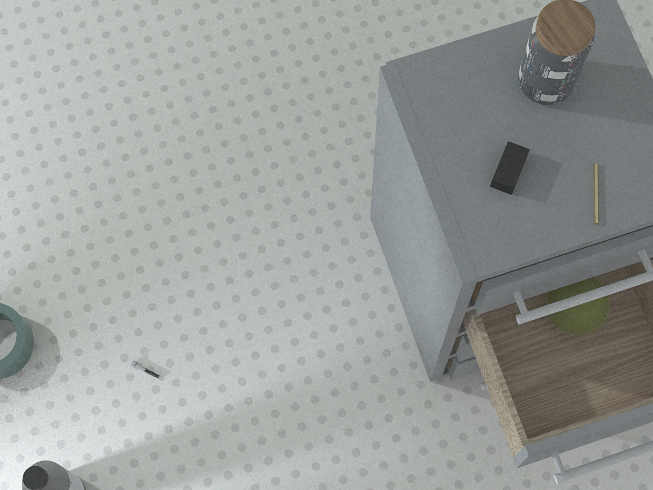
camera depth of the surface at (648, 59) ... 1.93 metres
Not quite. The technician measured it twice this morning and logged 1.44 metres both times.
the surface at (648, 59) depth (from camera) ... 1.44 metres
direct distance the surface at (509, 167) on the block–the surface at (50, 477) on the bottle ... 0.54 metres
